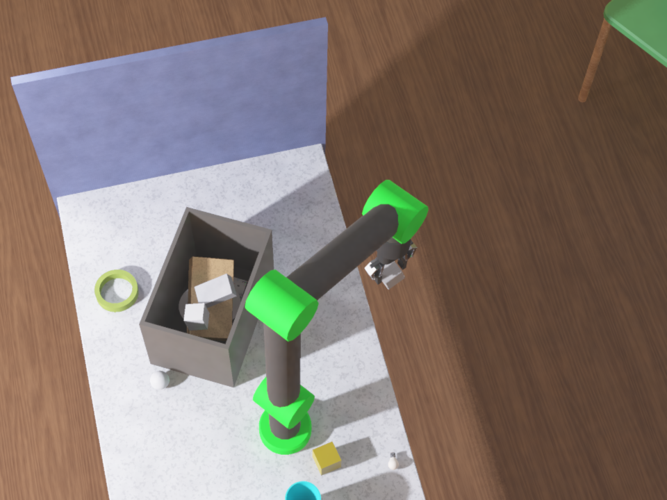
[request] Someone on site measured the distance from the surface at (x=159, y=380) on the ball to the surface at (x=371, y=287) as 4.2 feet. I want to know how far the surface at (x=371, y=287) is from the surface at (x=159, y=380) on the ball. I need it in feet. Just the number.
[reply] 4.2
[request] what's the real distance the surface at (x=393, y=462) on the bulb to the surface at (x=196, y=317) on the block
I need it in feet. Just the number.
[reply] 1.9
